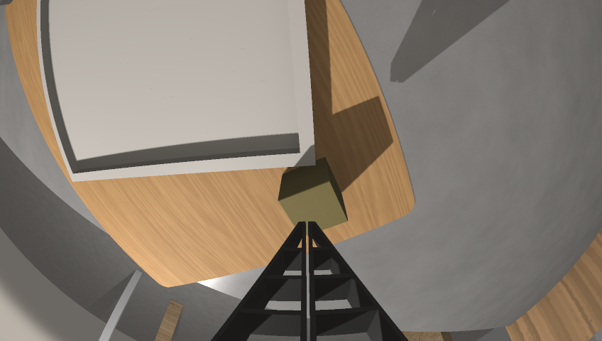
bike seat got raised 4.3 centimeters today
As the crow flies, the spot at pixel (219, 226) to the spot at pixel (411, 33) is 17.6 centimeters.
